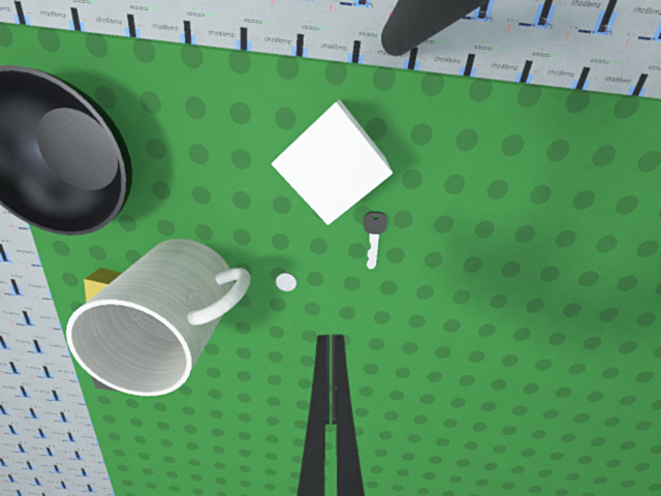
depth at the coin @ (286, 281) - 12.1 in.
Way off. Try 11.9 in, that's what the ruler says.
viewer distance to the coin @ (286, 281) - 11.9 in.
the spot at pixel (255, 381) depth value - 14.3 in.
